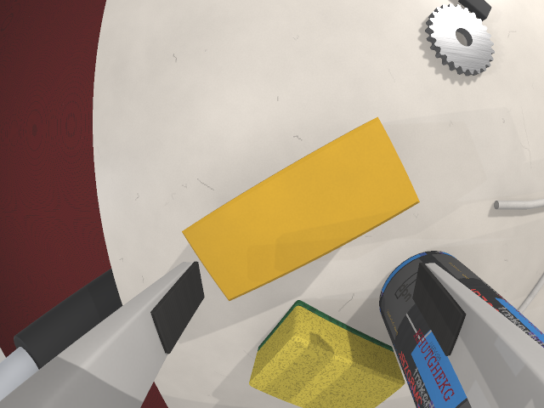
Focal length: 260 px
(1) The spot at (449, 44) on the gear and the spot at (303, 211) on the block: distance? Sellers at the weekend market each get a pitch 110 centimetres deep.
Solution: 13.8 centimetres
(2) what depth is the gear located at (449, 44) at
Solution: 11.4 centimetres
